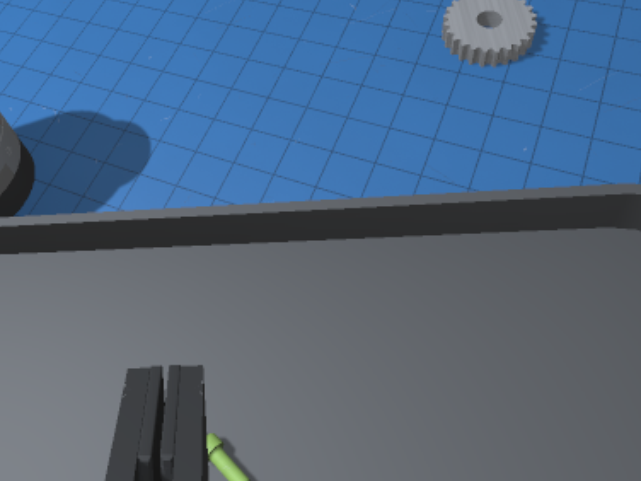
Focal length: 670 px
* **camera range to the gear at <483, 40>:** 27.8 cm.
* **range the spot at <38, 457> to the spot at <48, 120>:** 14.5 cm.
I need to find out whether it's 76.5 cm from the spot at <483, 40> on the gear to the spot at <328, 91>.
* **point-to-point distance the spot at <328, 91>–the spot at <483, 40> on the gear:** 6.5 cm.
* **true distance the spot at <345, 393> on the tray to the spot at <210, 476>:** 4.9 cm.
